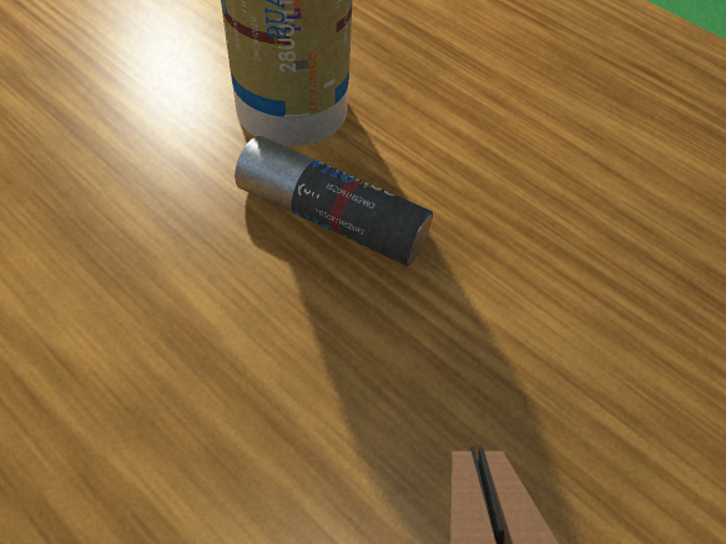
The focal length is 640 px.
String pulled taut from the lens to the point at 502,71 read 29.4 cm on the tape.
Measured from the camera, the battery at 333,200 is 21.8 cm away.
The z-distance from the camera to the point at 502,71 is 29.4 cm.
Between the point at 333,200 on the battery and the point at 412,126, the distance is 7 cm.
